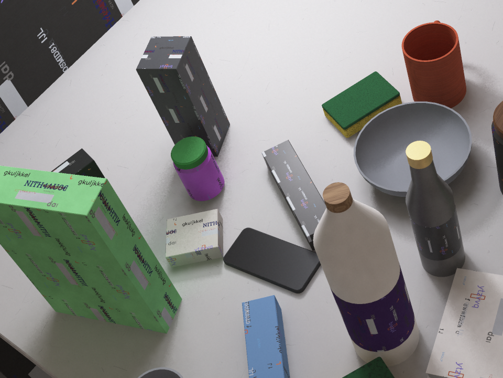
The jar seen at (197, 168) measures 2.4 inches across.
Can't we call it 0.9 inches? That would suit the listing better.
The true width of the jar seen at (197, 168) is 2.4 inches.
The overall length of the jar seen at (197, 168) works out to 4.1 inches.
